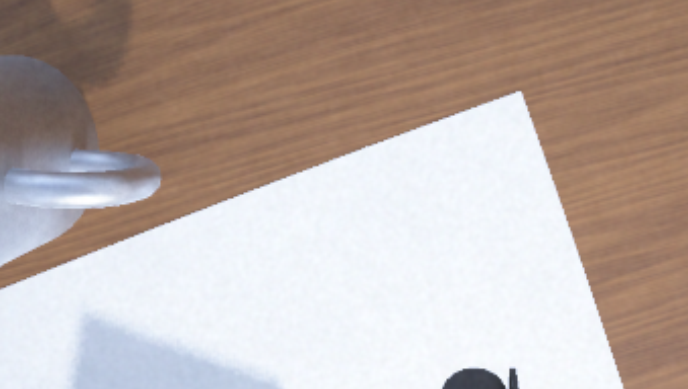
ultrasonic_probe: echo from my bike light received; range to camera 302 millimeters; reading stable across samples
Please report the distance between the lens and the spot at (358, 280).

It's roughly 284 millimeters from the lens.

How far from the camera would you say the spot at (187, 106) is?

It's 282 millimeters away.

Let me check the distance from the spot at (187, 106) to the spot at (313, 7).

54 millimeters or so.

